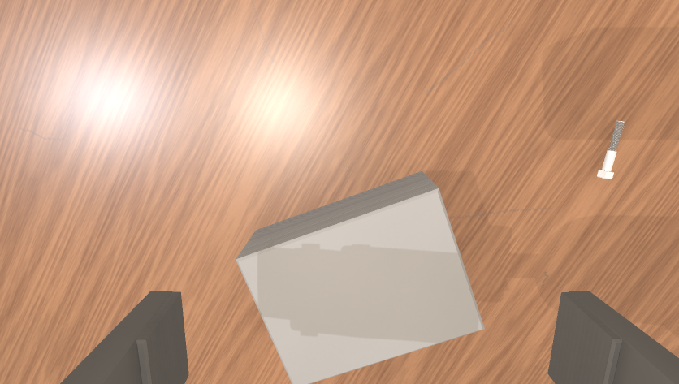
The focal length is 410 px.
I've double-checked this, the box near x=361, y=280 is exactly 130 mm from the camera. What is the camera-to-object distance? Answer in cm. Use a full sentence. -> The box near x=361, y=280 is at a depth of 13 cm.
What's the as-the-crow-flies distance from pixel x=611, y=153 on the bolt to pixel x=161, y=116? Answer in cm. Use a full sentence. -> The vector from pixel x=611, y=153 on the bolt to pixel x=161, y=116 has a length of 16.3 cm.
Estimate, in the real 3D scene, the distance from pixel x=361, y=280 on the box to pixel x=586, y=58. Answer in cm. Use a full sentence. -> From pixel x=361, y=280 on the box to pixel x=586, y=58 it is 11 cm.
